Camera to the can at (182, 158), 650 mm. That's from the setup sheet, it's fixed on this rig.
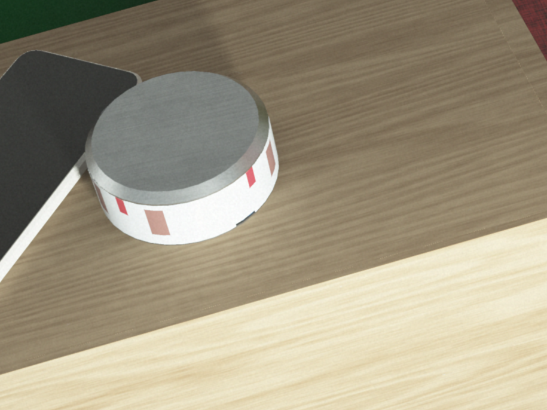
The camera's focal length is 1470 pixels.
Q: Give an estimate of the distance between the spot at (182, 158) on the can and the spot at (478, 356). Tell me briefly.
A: I get 172 mm.
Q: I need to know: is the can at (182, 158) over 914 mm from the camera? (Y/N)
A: N
